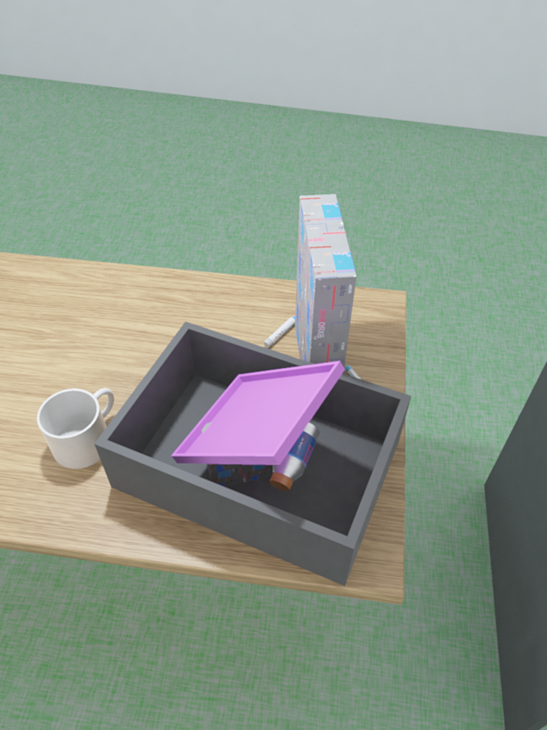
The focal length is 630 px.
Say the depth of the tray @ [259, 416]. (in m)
0.886
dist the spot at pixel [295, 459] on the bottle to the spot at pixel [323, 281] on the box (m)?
0.246
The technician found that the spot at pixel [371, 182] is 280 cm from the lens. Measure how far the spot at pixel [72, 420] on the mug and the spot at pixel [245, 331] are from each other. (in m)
0.36
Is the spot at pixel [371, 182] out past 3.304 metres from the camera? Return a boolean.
False
